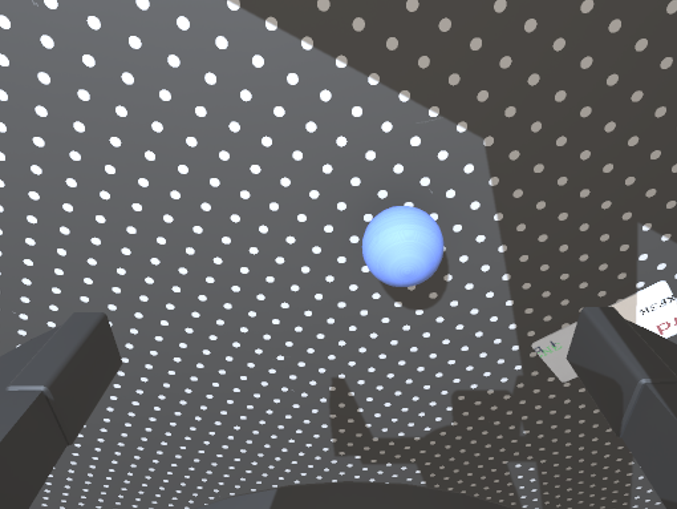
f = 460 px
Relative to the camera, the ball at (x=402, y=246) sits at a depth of 204 millimetres.
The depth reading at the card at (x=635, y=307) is 276 millimetres.
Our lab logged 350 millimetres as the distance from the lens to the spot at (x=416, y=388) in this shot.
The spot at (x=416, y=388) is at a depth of 350 millimetres.
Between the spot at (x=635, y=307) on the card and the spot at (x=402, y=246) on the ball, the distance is 189 millimetres.
